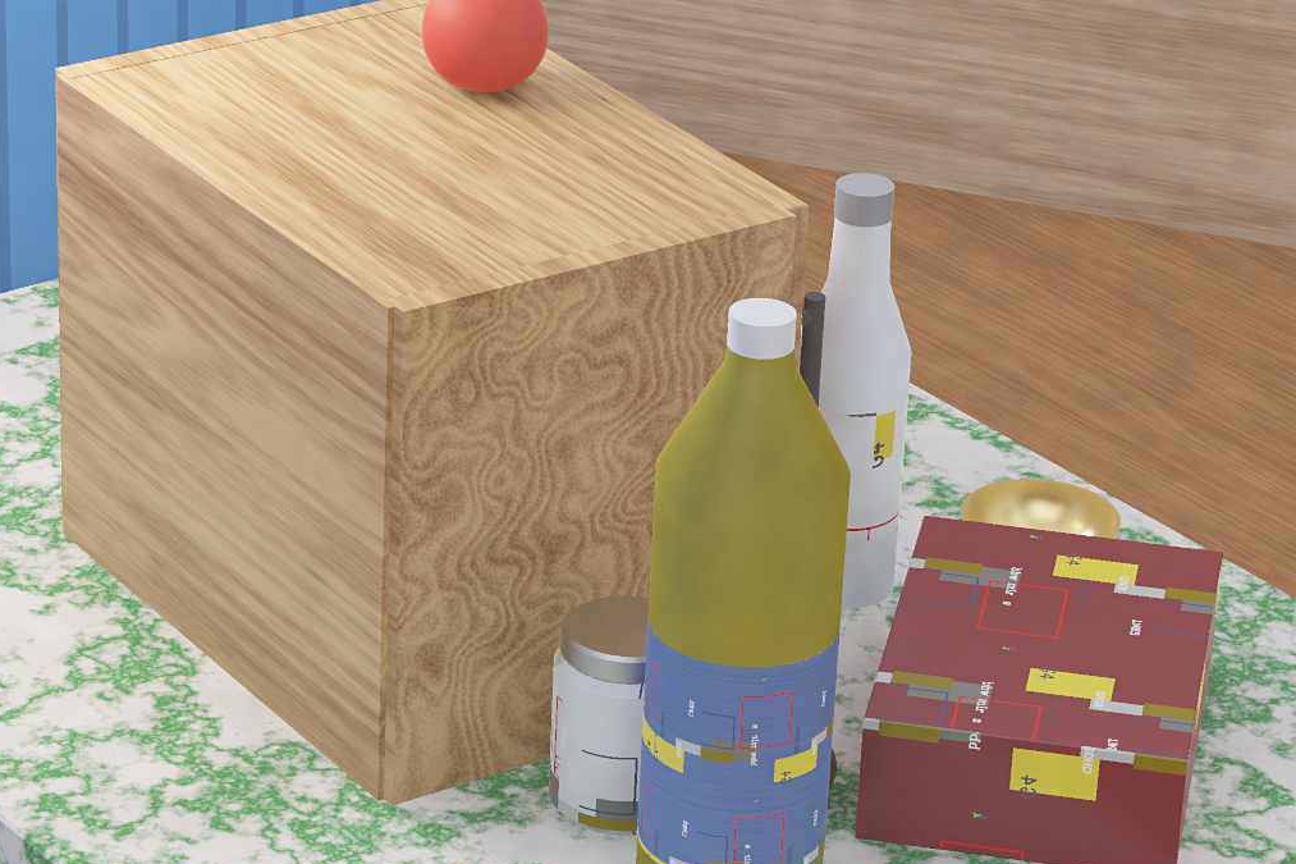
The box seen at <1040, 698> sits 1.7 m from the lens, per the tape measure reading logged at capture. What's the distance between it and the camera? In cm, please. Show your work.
Distance ≈ 170.0 cm (given)
There's nothing to calculate: the depth is 170.0 cm.
